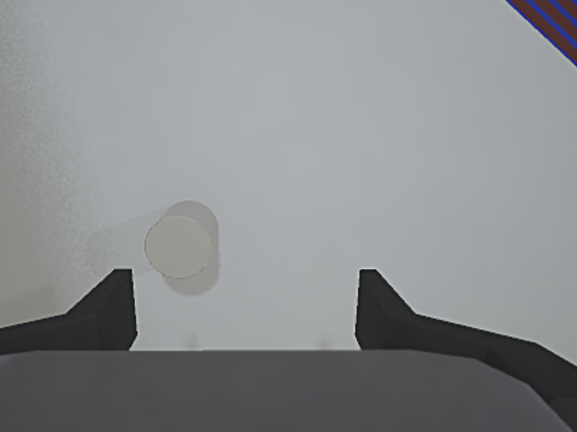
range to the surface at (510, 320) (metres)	0.233
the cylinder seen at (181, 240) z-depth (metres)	0.171
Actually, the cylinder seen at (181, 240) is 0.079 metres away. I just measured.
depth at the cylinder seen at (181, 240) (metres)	0.079
